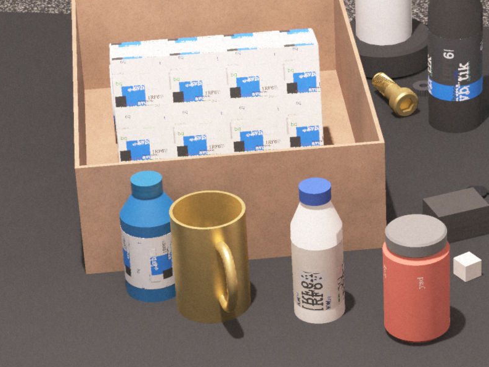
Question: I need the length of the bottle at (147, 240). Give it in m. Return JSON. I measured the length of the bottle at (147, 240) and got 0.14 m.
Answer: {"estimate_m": 0.14}

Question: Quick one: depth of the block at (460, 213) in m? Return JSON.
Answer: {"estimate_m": 2.25}

